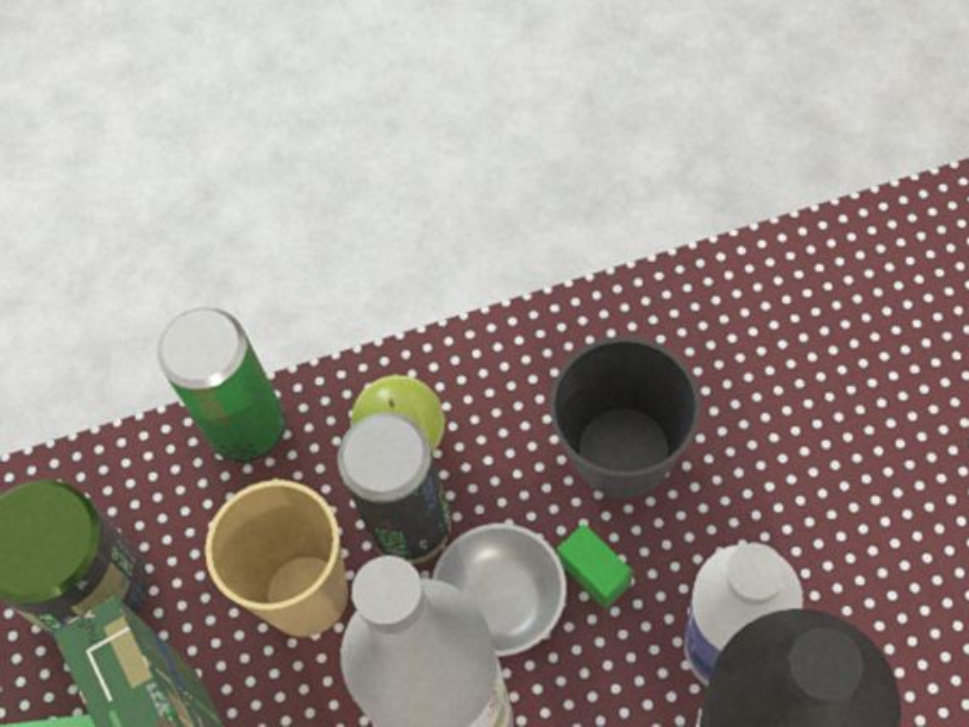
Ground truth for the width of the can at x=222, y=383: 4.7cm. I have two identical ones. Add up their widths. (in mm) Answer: 94
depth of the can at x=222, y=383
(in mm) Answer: 809
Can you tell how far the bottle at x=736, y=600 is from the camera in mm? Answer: 732
